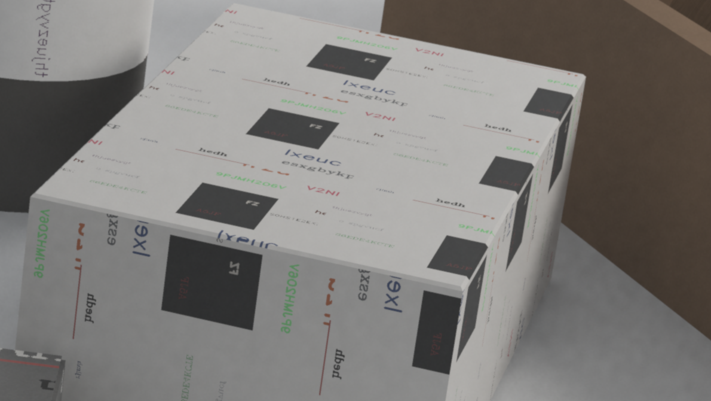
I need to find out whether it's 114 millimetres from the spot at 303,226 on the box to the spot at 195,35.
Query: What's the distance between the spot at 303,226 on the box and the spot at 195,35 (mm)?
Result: 329
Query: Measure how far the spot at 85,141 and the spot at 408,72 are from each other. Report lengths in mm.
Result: 100
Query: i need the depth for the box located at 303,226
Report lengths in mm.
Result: 678
